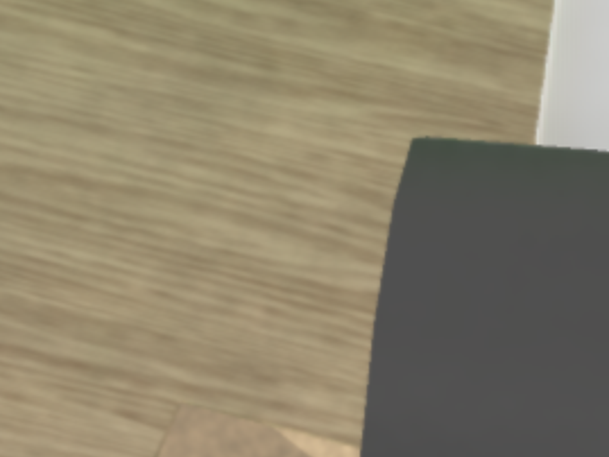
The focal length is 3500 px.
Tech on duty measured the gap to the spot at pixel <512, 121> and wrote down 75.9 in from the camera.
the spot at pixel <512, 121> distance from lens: 75.9 in.
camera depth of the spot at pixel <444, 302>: 17.9 in.
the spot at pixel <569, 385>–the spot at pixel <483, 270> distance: 0.8 in.
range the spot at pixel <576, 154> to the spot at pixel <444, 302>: 1.4 in.
